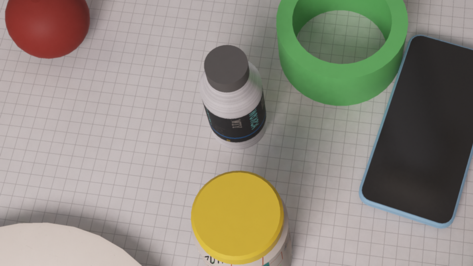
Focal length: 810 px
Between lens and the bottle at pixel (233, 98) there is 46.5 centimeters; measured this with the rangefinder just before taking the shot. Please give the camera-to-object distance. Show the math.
Depth ≈ 46.5 cm (from the question)
There's nothing to calculate: the depth is 46.5 cm.
